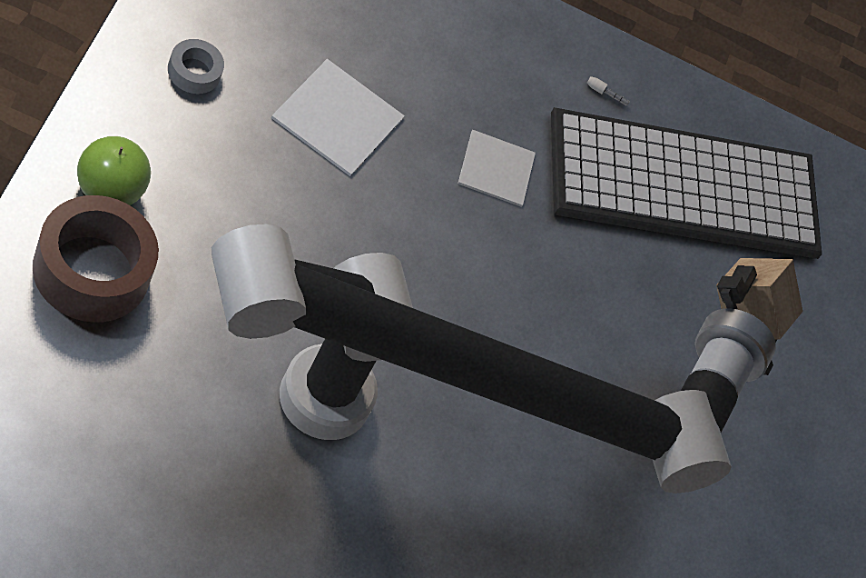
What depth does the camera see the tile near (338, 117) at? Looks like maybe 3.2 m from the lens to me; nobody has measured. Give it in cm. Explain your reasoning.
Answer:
Physical span: about 10.0 cm
Edge pixels: (299, 88), (377, 145)
Span in pixels = sqrt((377 - 299)^2 + (145 - 88)^2) = 97 px
Focal length: about 2310 px
Distance from the camera = focal length * physical span / span in pixels = 2310 * 10.0 / 97 = 238.1 cm
